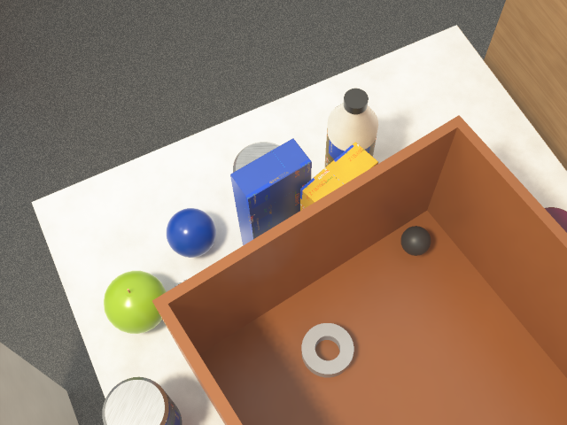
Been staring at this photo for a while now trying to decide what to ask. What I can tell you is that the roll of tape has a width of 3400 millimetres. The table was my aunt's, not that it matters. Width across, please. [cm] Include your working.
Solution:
3400 millimetres can't be right, so I'll go by the picture.
Depth ≈ 91.8 cm
Edge pixels: (301, 350), (353, 350)
Span in pixels = 353 − 301 = 52 px
Focal length ≈ 730 px
Actual span = depth × span in pixels ÷ focal length = 91.8 × 52 ÷ 730 = 6.5 cm
